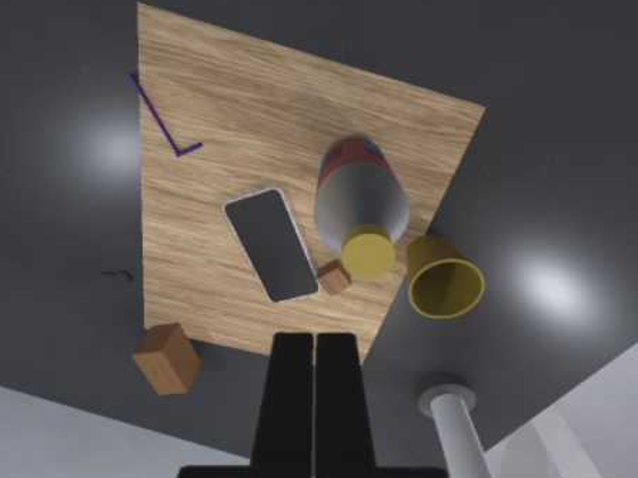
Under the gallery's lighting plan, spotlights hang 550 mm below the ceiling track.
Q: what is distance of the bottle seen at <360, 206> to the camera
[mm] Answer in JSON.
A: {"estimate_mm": 194}
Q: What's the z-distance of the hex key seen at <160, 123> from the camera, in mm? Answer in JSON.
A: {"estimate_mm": 327}
